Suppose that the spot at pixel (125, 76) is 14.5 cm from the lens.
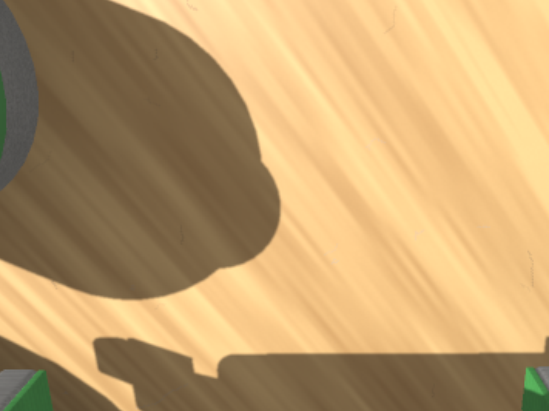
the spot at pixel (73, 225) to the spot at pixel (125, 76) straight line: 4 cm
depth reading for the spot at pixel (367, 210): 14.9 cm
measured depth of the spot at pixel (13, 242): 16 cm
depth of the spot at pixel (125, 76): 14.5 cm
